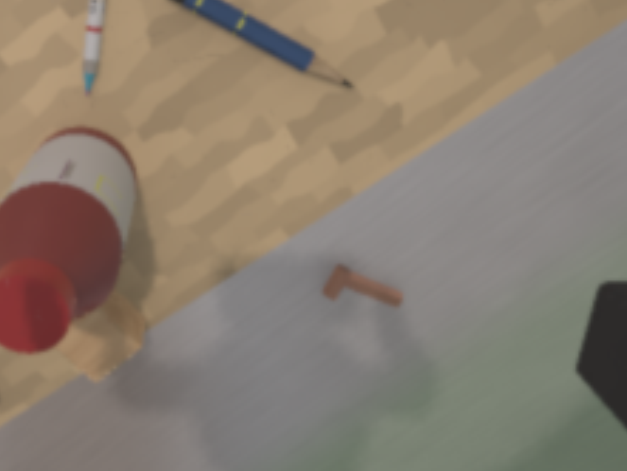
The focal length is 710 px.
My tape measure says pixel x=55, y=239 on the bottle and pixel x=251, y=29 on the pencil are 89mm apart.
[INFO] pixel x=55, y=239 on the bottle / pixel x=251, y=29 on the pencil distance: 89mm
